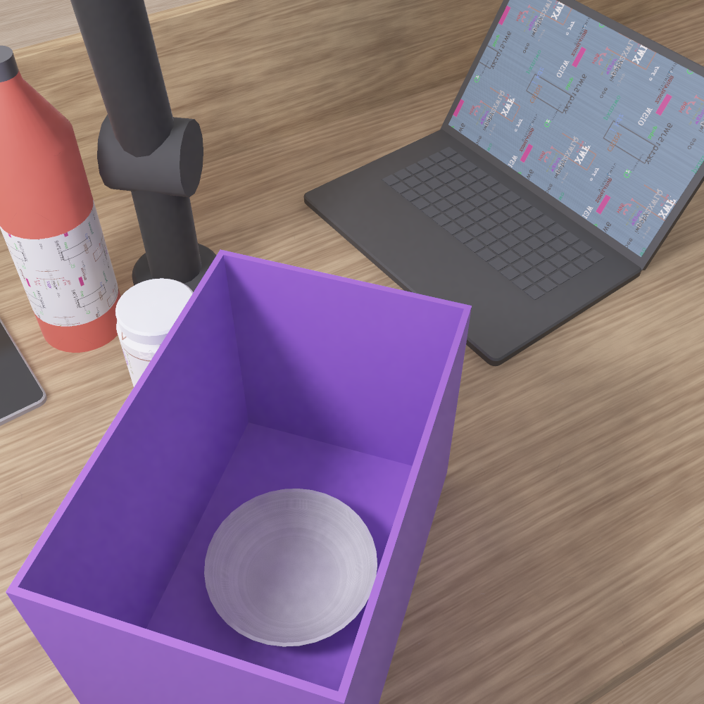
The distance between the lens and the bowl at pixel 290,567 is 728 millimeters.
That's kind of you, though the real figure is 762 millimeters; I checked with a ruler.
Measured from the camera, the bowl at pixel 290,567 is 762 millimeters away.
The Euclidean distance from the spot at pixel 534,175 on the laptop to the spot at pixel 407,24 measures 285 millimeters.
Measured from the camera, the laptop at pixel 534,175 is 1096 millimeters away.
